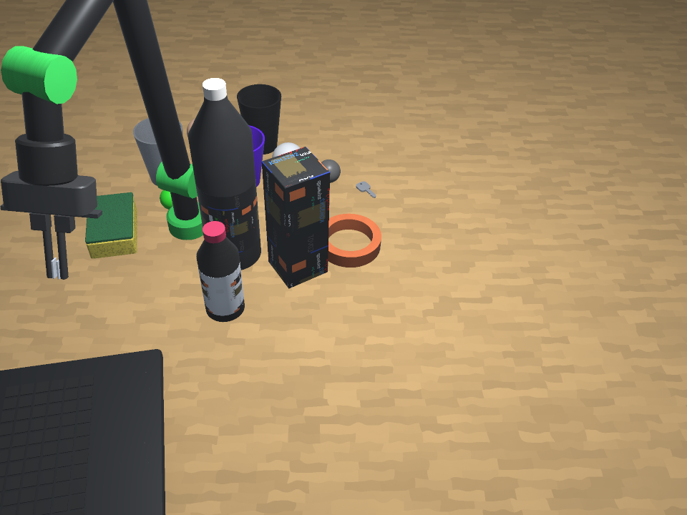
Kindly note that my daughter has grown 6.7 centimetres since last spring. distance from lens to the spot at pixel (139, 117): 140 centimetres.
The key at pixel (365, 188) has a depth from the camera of 126 centimetres.
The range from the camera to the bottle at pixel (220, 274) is 95 centimetres.
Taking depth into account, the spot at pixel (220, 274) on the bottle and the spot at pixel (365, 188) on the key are 41 centimetres apart.
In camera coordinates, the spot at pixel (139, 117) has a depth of 140 centimetres.
